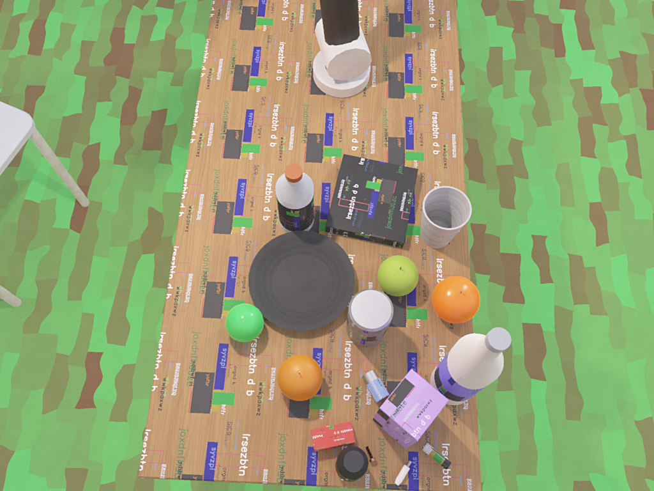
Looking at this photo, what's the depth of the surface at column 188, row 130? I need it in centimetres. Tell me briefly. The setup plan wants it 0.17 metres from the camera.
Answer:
214.4 centimeters or so.
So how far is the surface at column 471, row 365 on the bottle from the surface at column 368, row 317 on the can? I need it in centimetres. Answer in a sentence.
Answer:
It's about 19.8 centimeters.
